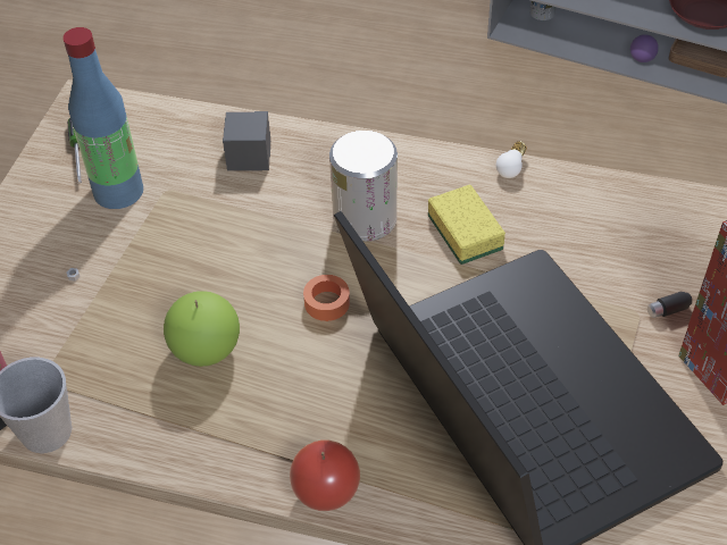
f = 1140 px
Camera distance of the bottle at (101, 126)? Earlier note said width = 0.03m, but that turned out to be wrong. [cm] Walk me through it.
Actual span: about 5.8 cm
Edge pixels: (73, 124), (125, 111)
Span in pixels = sqrt((125 - 73)^2 + (124 - 111)^2) = 54 px
Distance from the camera = focal length * actual span / span in pixels = 1140 * 5.8 / 54 = 122.4 cm
